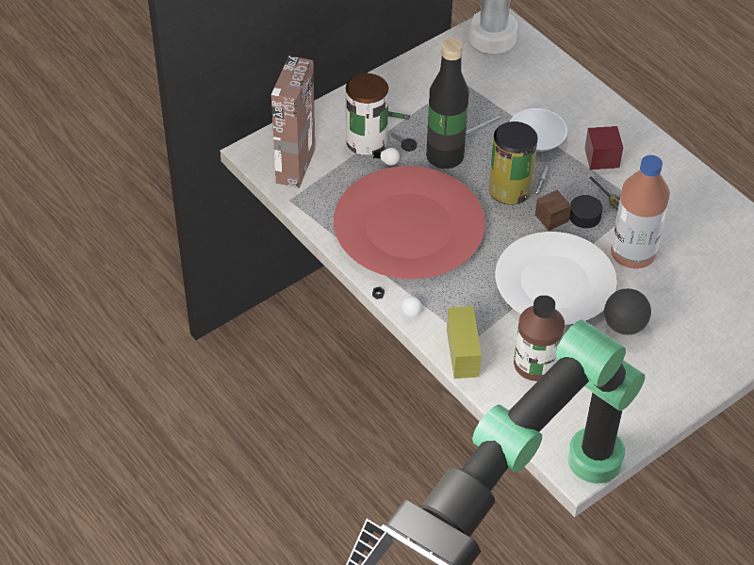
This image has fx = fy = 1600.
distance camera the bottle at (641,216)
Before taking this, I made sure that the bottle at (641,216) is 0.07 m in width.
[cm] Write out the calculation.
Physical size = 7.0 cm (your figure)
Opposite edges: (618, 207), (664, 216)
Size in pixels = √((664 - 618)² + (216 - 207)²) = 47 px
Distance = focal length × physical size / size in pixels = 1600 × 7.0 / 47 = 238.3 cm
